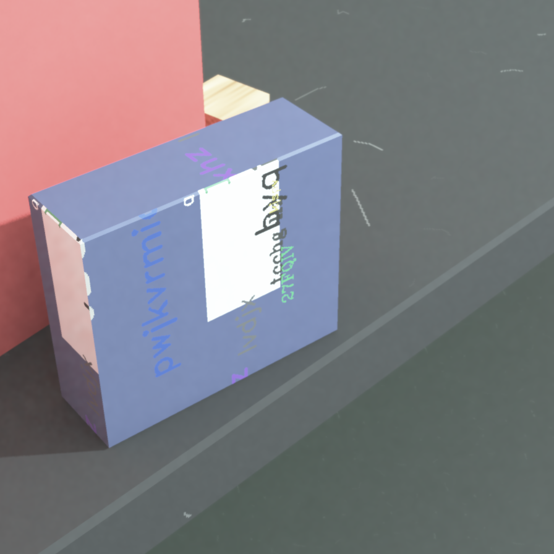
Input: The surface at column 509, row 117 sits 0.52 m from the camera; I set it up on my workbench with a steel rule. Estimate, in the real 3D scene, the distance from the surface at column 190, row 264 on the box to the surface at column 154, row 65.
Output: It comes to 0.089 m.
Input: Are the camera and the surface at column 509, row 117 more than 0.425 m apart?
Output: yes
